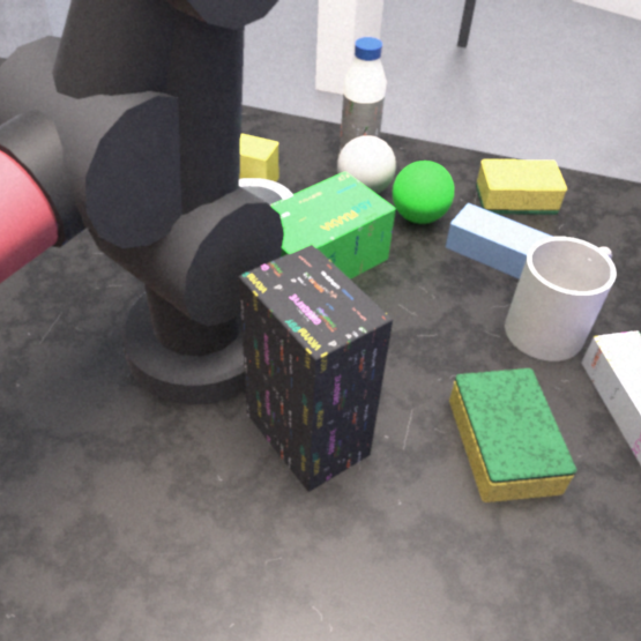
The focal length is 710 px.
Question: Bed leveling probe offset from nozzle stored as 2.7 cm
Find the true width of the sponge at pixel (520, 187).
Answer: approx. 6.2 cm

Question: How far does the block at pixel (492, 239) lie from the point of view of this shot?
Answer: approx. 73.3 cm

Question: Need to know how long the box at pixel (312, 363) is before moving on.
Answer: approx. 19 cm

